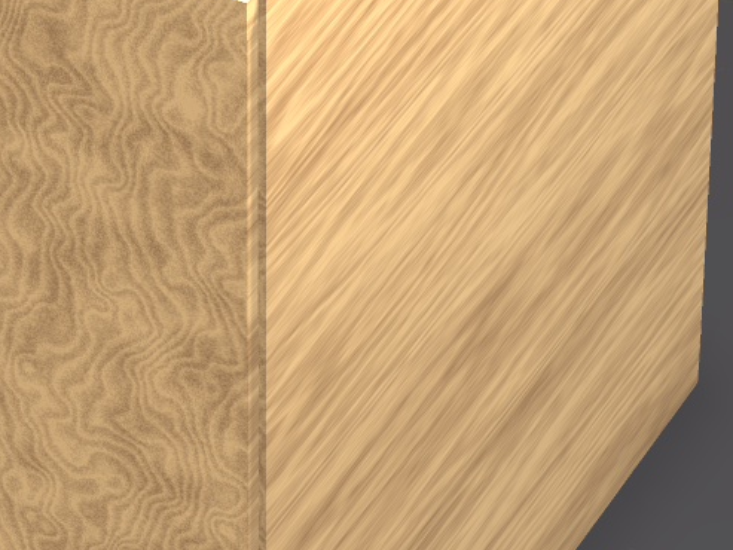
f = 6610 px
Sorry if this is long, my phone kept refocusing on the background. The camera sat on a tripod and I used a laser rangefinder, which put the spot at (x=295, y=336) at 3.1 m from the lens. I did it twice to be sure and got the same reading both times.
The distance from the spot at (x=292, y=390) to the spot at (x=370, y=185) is 0.1 m.
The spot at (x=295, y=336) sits 3.1 m from the camera.
